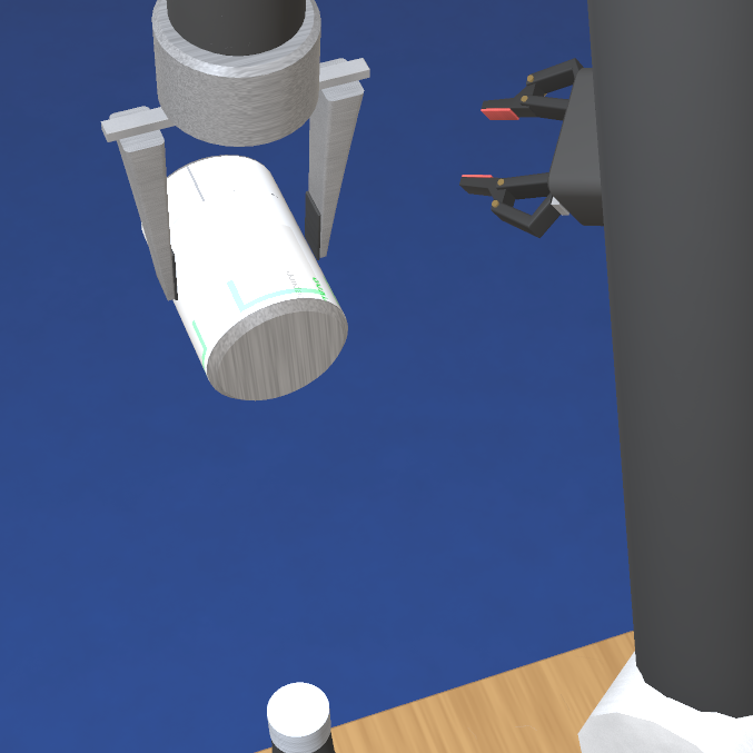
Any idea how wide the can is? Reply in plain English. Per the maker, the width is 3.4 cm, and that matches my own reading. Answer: Width-wise, the can comes in at 3.4 cm.
